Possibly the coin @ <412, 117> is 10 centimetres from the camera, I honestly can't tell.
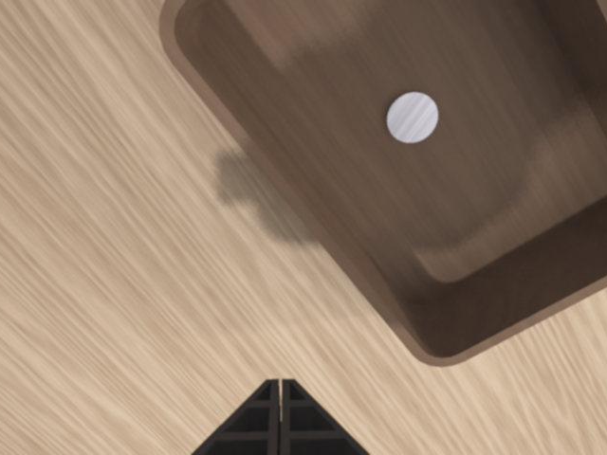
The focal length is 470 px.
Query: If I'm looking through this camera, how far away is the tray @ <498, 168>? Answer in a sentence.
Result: Relative to the camera, the tray @ <498, 168> sits at a depth of 18.7 centimetres.
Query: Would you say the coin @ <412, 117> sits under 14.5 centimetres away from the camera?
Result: no
